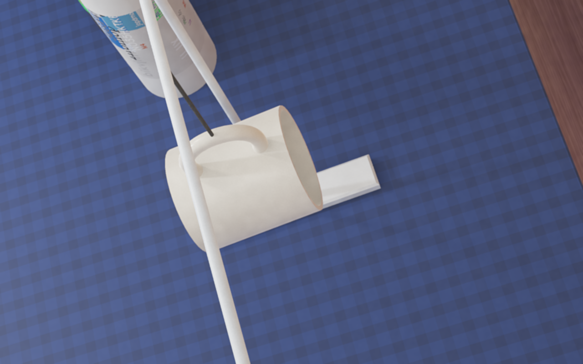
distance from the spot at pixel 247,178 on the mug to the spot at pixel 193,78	33 cm.
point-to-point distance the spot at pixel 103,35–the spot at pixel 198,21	13.1 cm.
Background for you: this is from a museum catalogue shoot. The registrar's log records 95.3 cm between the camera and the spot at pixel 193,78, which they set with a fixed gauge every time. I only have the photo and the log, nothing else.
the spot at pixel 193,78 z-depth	95.3 cm.
